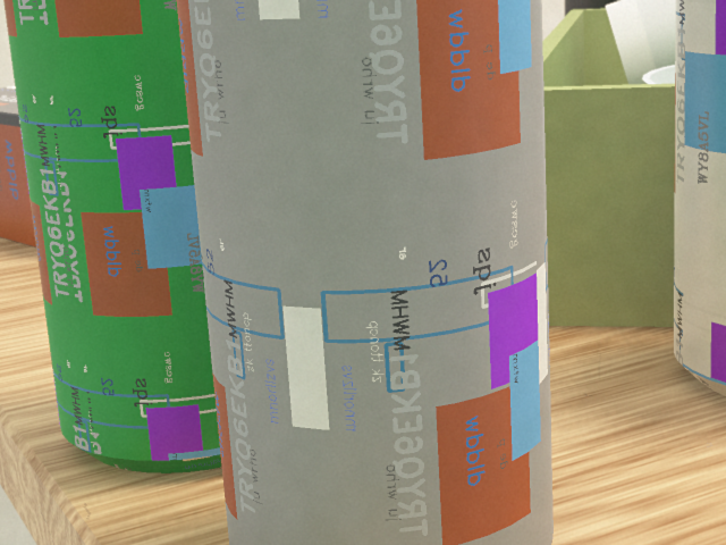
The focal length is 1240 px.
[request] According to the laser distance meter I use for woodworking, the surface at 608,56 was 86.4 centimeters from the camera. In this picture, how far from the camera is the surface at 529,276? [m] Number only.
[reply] 0.263
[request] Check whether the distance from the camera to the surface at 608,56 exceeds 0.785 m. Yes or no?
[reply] Yes.
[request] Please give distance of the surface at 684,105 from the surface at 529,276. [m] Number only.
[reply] 0.139
